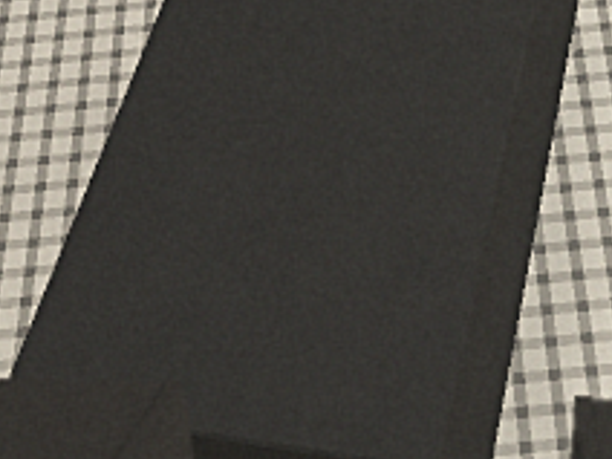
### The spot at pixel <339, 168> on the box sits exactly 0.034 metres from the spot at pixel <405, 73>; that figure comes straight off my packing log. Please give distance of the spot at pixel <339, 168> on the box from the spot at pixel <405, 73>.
0.034 metres

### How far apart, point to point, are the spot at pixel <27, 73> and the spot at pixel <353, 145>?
~0.22 metres

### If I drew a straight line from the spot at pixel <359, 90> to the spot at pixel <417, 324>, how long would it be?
~0.072 metres

